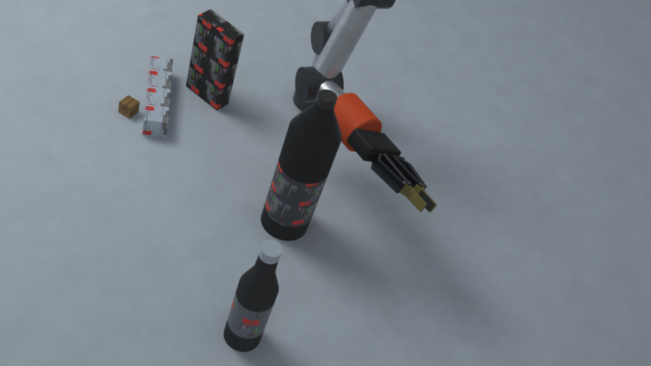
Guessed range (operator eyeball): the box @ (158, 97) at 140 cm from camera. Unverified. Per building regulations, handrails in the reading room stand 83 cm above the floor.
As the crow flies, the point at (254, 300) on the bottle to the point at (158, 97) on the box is 55 cm.
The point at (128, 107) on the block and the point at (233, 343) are 53 cm apart.
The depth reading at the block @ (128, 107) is 149 cm.
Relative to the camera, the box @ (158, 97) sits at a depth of 151 cm.
